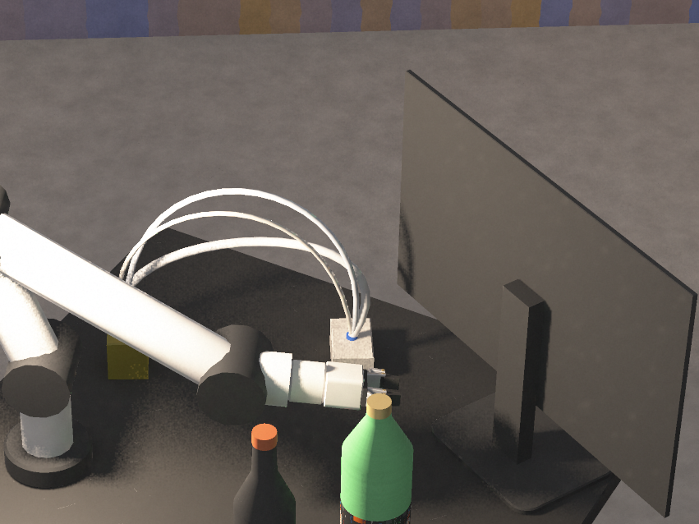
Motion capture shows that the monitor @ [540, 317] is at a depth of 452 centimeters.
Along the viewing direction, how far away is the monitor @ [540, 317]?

452 centimeters

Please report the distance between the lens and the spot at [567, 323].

447 centimeters

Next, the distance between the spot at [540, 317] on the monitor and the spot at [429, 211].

34 centimeters

